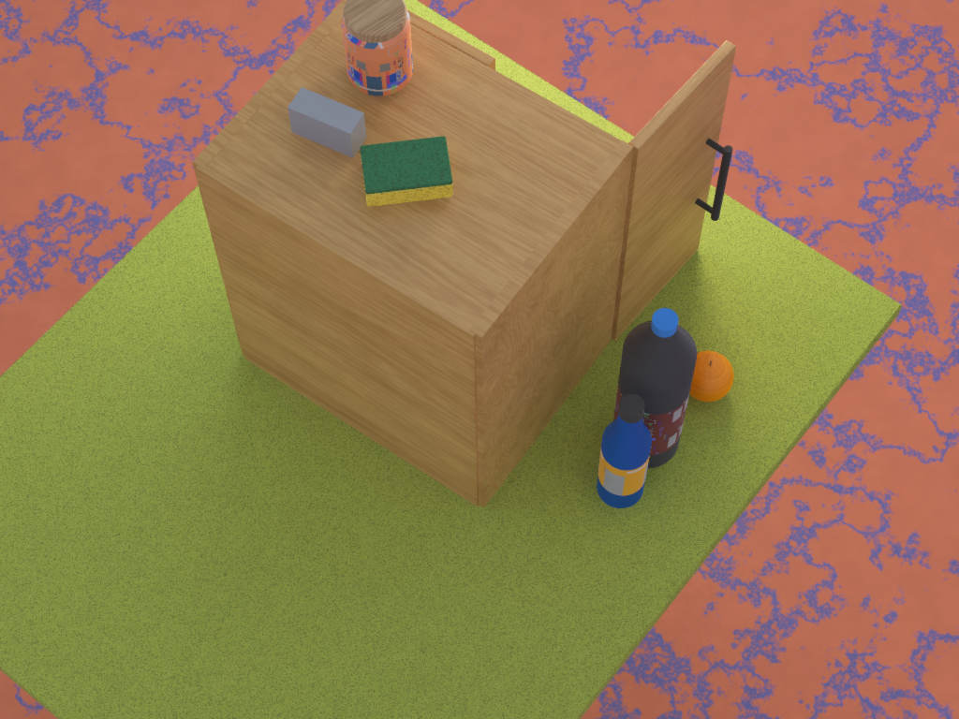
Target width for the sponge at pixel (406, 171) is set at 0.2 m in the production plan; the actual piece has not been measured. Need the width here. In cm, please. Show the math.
Distance from the camera ≈ 196.1 cm
Opposite edges: (364, 176), (449, 166)
Size in pixels = √((449 - 364)² + (176 - 166)²) = 86 px
Focal length ≈ 1800 px
Actual size = distance from the camera × size in pixels / focal length = 196.1 × 86 / 1800 = 9.4 cm
